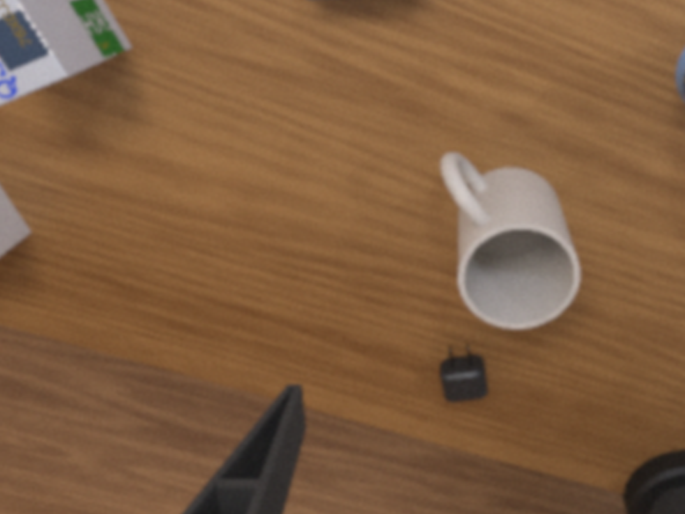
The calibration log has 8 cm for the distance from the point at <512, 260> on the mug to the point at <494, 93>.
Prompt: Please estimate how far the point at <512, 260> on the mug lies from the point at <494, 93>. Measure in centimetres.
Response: 8

